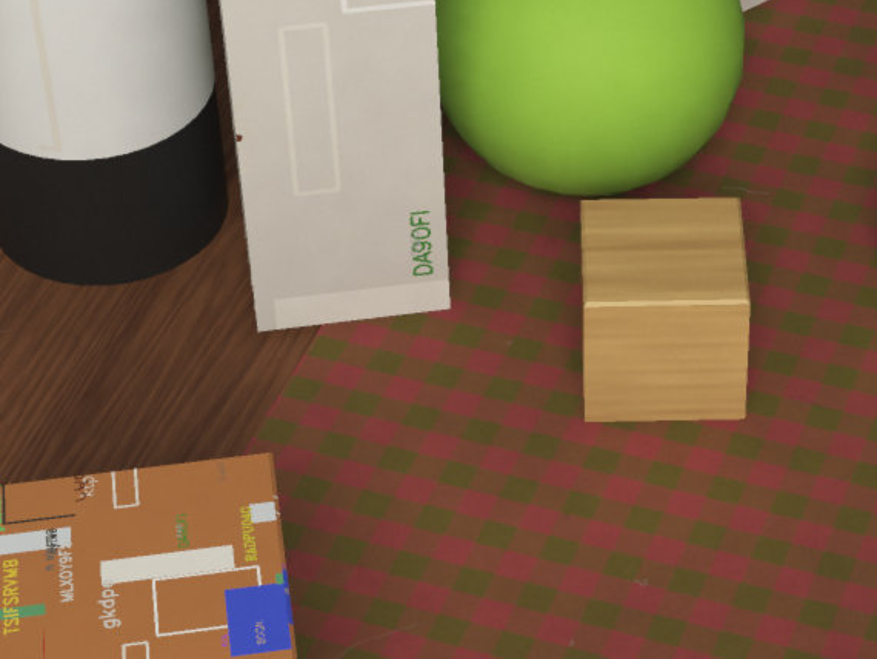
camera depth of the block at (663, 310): 631mm
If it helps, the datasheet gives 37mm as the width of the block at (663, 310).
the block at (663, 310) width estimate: 37mm
